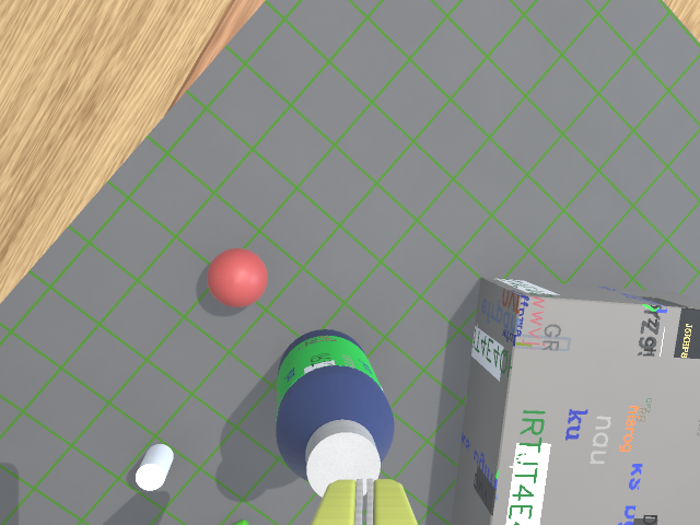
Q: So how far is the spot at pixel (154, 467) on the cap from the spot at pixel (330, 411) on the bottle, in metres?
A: It's about 0.131 m.
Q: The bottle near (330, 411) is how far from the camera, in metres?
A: It's 0.254 m away.
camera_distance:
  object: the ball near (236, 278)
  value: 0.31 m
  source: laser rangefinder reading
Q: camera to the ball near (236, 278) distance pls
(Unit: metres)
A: 0.31 m from the camera.
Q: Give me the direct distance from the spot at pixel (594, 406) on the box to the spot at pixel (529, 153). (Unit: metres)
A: Straight line: 0.151 m.
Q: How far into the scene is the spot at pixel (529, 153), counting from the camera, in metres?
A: That's 0.352 m.
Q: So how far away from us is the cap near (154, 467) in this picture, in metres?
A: That's 0.326 m.
